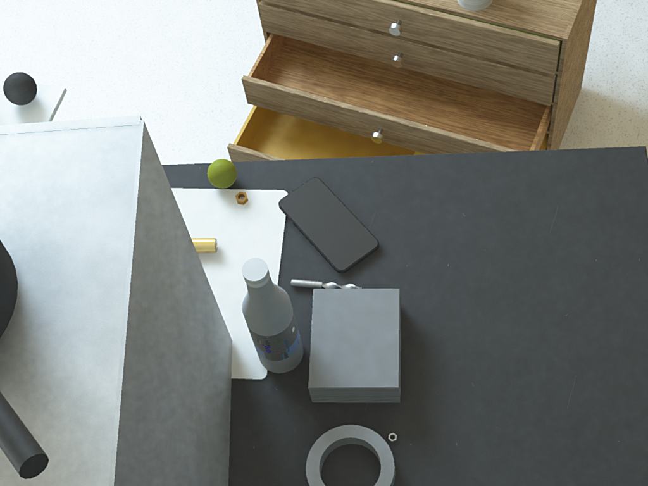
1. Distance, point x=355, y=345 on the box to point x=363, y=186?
27.7 centimetres
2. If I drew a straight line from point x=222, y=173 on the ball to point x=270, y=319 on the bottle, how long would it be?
32.2 centimetres
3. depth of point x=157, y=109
270.3 centimetres
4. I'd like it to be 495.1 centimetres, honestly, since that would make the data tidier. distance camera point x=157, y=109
270.3 centimetres
